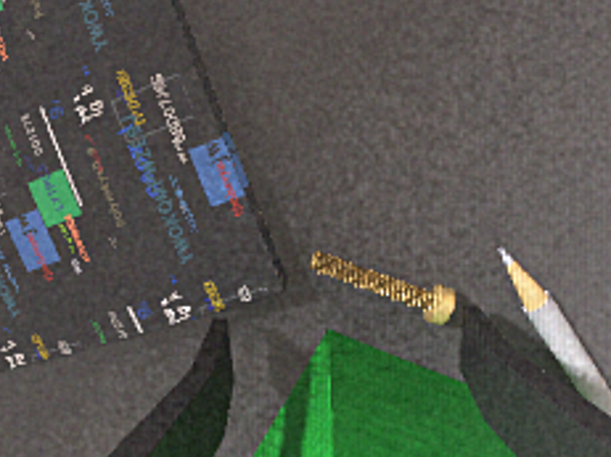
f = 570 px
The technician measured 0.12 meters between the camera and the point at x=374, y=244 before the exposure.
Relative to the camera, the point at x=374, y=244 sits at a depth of 0.12 meters.
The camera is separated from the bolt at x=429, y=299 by 0.117 meters.
